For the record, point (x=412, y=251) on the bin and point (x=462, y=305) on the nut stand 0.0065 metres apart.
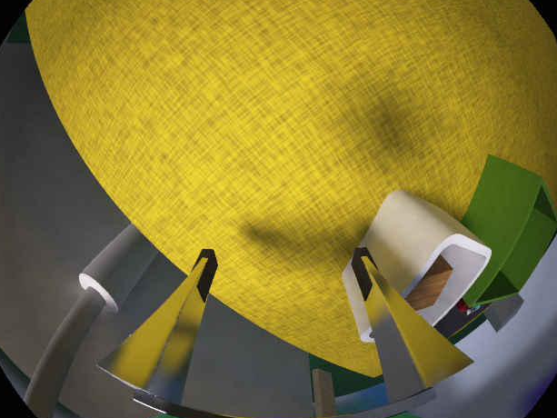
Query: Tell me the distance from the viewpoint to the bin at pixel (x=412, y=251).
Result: 0.108 metres
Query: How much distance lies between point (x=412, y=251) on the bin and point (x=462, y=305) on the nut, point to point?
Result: That 0.0065 metres doesn't fit this picture. I'd estimate 0.322 metres.
